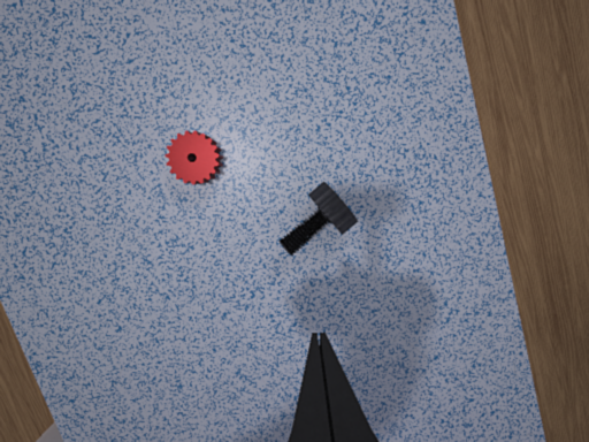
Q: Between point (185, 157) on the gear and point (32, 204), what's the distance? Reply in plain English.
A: The 3D distance between point (185, 157) on the gear and point (32, 204) comes to 162 millimetres.
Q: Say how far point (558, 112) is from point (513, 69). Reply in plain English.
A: From point (558, 112) to point (513, 69) it is 228 millimetres.
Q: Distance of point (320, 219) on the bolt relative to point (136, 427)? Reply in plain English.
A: As the crow flies, point (320, 219) on the bolt to point (136, 427) is 298 millimetres.
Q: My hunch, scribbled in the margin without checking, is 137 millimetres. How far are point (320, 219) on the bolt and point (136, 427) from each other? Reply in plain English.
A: Between point (320, 219) on the bolt and point (136, 427), the distance is 298 millimetres.
